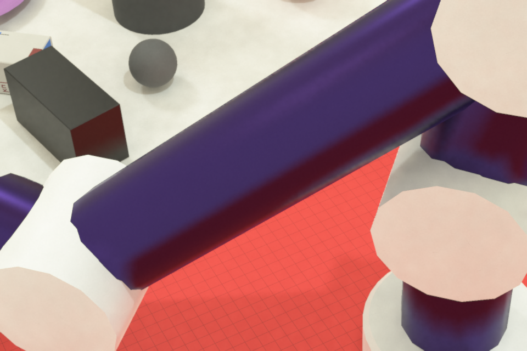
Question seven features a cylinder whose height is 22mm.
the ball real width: 42mm
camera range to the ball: 988mm
